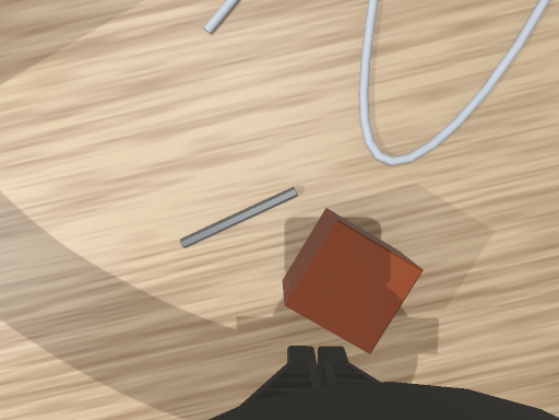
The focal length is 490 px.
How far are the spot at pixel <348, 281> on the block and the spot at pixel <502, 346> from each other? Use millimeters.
roughly 139 mm

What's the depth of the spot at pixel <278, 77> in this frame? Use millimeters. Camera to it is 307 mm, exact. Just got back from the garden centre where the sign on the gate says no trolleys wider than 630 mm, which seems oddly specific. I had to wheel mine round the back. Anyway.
Depth: 307 mm.

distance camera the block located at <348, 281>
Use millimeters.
The depth is 267 mm.

